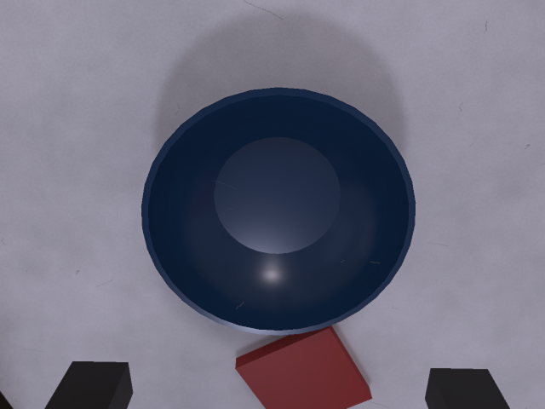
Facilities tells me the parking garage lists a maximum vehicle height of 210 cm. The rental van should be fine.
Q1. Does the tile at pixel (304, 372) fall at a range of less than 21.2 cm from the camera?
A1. Nope

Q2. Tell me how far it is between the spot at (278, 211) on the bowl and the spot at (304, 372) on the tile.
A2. Approx. 10.7 cm

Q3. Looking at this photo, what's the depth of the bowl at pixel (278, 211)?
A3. Approx. 23.4 cm

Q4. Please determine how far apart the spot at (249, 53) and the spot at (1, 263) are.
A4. Approx. 18 cm

